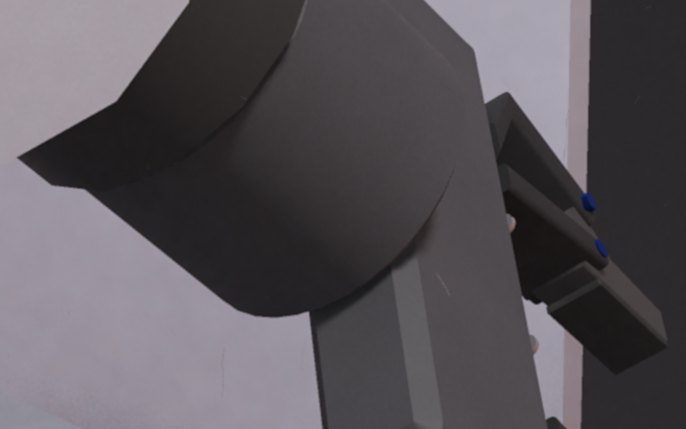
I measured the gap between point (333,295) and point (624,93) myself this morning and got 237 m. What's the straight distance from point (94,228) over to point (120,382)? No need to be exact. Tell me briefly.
Close to 9 cm.
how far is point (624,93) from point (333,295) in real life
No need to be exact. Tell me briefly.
It looks closer to 237 cm, so I'd double-check that 237 m.
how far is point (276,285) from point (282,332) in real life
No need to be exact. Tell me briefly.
About 81 cm.
